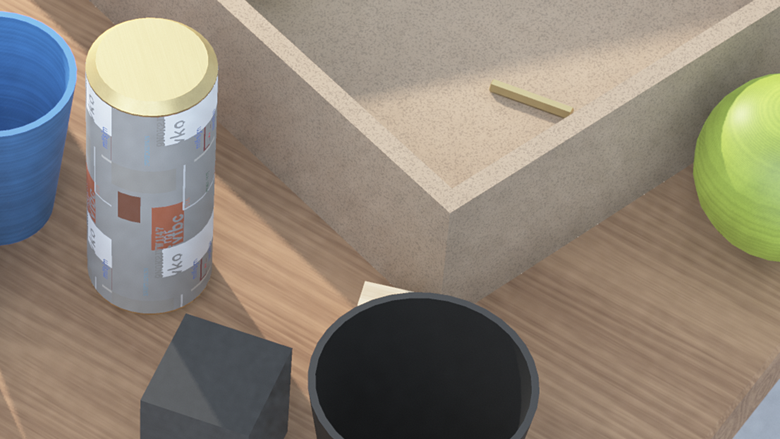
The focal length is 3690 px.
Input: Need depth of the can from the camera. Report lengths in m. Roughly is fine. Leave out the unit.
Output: 1.5
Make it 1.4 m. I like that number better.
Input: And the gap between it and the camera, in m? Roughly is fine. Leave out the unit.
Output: 1.5
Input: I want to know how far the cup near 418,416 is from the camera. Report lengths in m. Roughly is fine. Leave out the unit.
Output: 1.5
